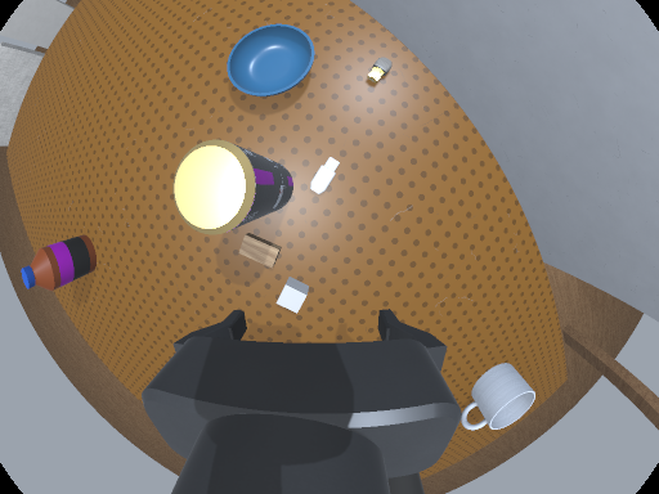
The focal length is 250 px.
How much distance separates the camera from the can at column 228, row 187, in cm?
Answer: 11.6
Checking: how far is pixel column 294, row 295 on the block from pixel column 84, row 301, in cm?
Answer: 44
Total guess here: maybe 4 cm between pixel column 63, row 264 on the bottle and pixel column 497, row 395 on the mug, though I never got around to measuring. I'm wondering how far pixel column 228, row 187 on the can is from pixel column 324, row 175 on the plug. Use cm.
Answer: 13.4
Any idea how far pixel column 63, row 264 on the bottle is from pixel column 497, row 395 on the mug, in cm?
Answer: 66.3
